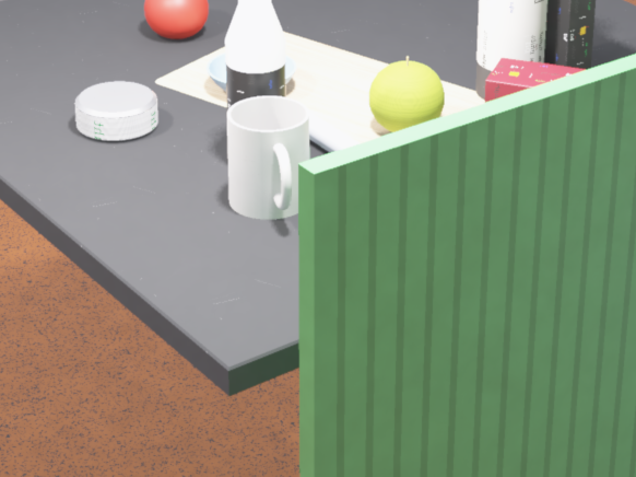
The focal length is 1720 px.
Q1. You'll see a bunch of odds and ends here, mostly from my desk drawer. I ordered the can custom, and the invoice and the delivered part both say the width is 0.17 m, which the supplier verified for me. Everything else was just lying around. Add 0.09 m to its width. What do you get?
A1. 0.26 m.

